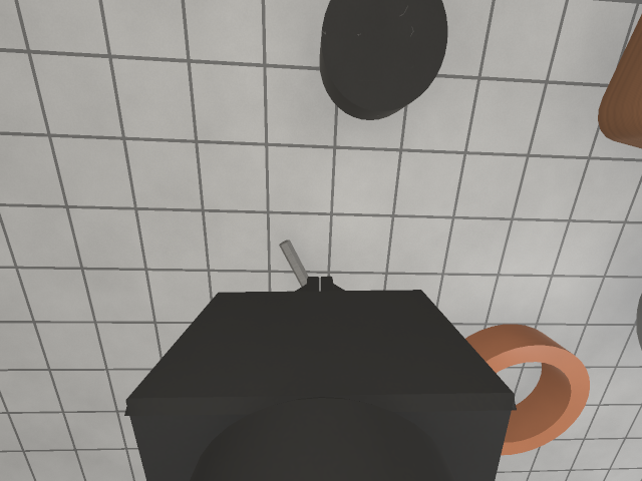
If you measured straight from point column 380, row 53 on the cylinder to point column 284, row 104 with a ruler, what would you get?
6 centimeters

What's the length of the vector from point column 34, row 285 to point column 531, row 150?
33 centimeters

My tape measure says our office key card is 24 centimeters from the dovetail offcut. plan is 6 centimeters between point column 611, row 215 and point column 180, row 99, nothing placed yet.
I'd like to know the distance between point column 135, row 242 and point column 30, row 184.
6 centimeters

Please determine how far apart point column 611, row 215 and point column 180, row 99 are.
29 centimeters

